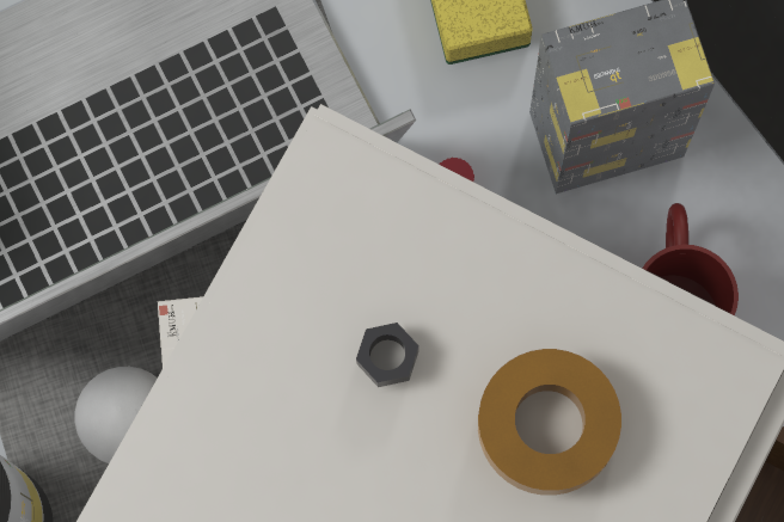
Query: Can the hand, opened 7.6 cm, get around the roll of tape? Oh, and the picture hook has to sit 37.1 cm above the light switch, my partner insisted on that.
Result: yep
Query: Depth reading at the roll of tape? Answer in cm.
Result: 100.7
